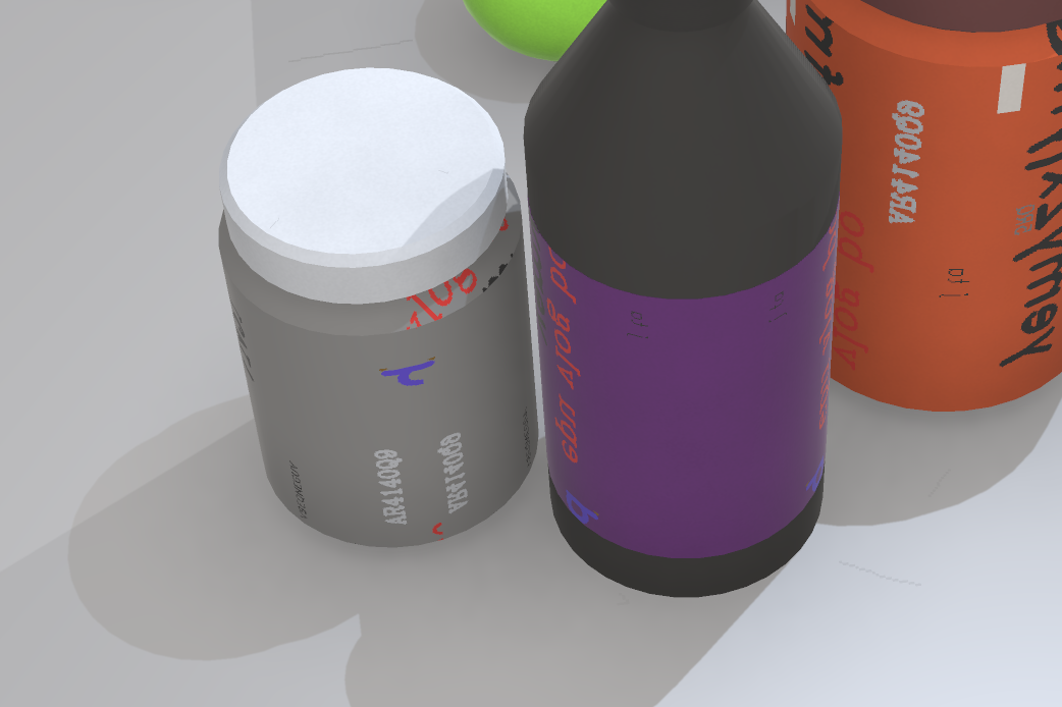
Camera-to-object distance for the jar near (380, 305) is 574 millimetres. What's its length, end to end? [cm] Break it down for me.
Depth: about 57.4 cm (your figure)
Edges: (357, 68), (395, 547)
Apparent size = sqrt((395 - 357)^2 + (547 - 68)^2) = 481 px
Focal length: about 2540 px
Actual size = depth * apparent size / focal length = 57.4 * 481 / 2540 = 10.9 cm
